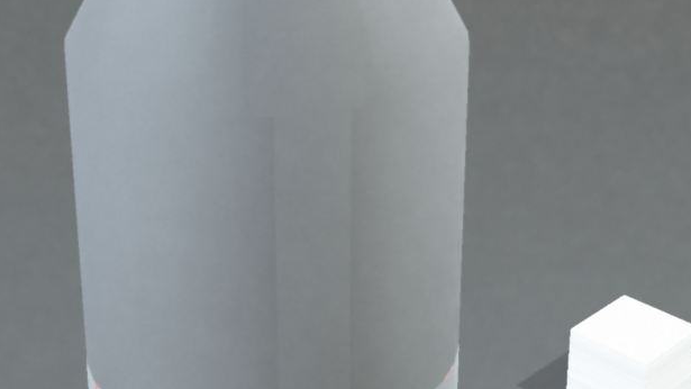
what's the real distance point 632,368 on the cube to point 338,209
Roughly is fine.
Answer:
approx. 30 cm
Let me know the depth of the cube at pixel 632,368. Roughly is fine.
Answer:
approx. 61 cm
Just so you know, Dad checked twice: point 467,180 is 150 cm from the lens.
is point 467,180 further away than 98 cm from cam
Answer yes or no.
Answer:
yes
